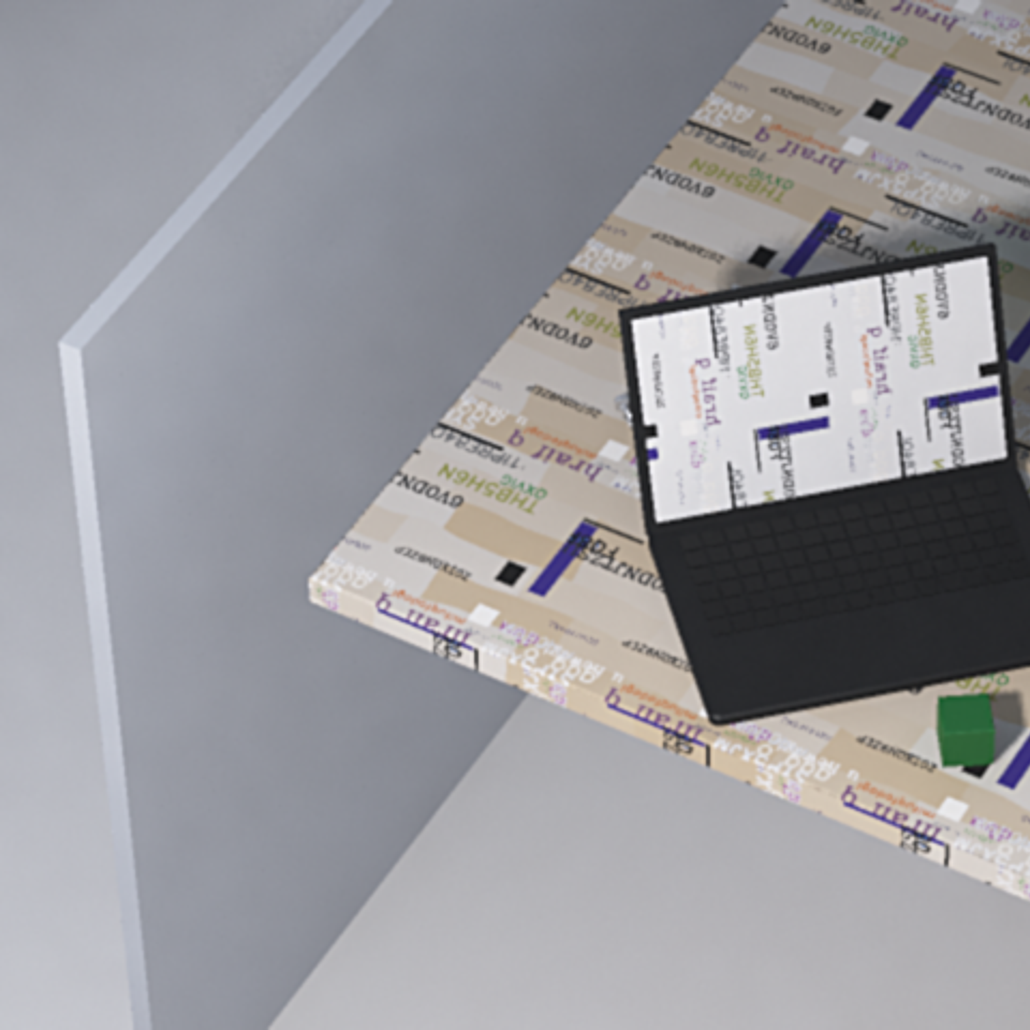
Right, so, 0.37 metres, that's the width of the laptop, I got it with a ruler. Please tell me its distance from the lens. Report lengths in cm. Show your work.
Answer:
Physical span = 37.0 cm (given)
Endpoints: (645, 522), (1016, 451)
Apparent span = √((1016 − 645)² + (522 − 451)²) = 378 px
Focal length ≈ 5950 px
Distance = focal length × physical span / apparent span = 5950 × 37.0 / 378 = 582.4 cm
